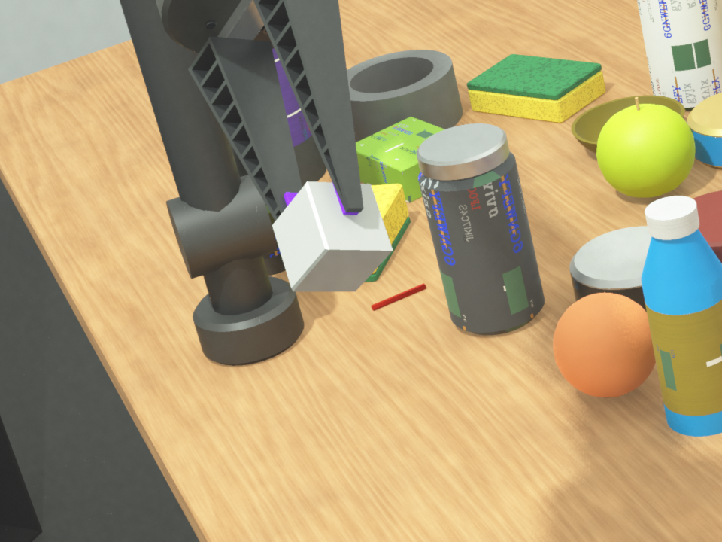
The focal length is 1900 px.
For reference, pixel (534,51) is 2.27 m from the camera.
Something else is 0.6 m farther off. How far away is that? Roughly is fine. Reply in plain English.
That would be 2.87 m.
